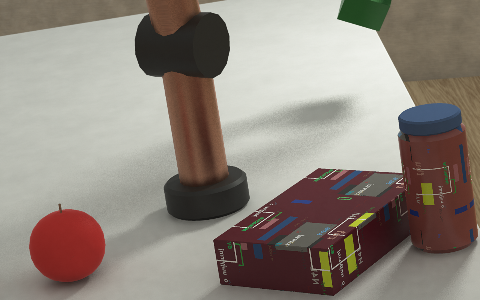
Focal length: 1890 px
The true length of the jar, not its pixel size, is 0.15 m.
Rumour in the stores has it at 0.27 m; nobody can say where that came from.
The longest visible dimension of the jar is 0.15 m.
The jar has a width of 0.07 m.
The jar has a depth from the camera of 1.9 m.
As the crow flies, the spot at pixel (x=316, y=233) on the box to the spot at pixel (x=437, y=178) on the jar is 0.13 m.
